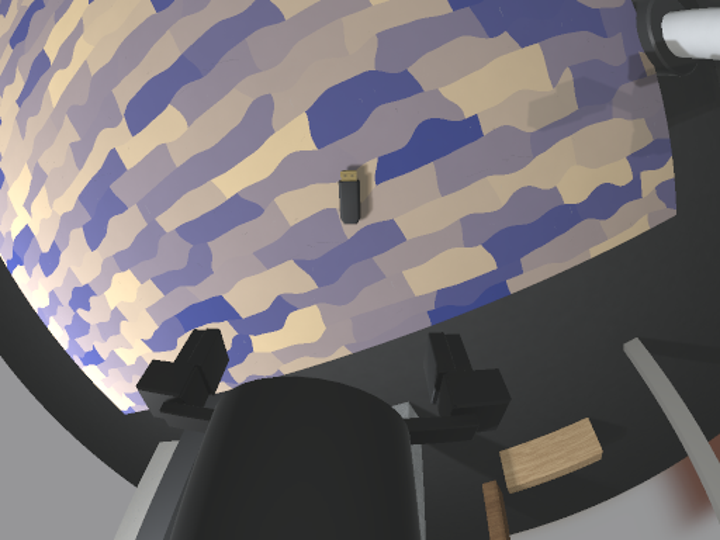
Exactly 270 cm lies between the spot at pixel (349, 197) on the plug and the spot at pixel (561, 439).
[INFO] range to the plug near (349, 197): 36.8 cm.
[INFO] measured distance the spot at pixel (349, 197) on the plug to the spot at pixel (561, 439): 270 cm.
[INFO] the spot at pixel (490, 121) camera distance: 32.3 cm.
